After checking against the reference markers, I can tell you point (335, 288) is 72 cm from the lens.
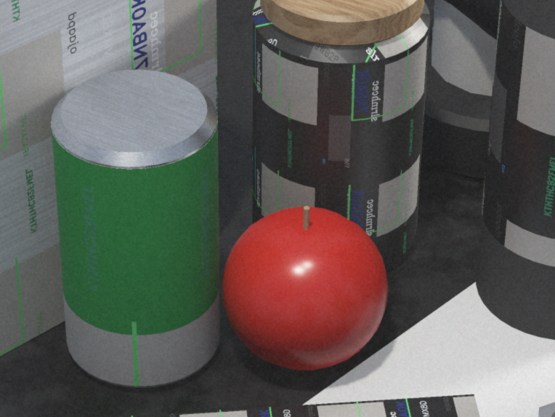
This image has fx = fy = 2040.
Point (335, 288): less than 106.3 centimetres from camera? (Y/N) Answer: Y
